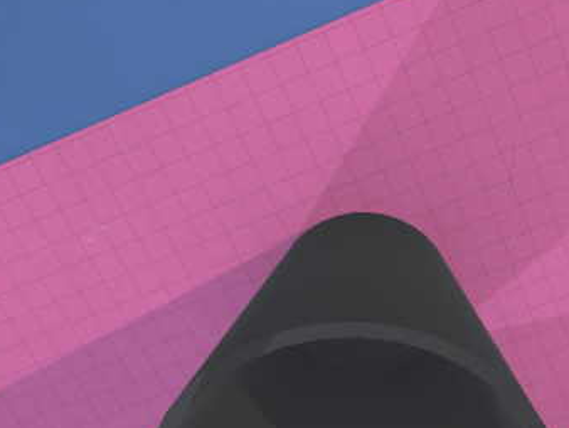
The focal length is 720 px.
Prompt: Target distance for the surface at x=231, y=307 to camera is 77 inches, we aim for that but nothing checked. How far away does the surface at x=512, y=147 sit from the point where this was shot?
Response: Around 8.1 inches.

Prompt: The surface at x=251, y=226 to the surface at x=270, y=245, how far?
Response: Around 0.3 inches.

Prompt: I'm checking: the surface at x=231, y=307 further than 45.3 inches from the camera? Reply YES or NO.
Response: NO.

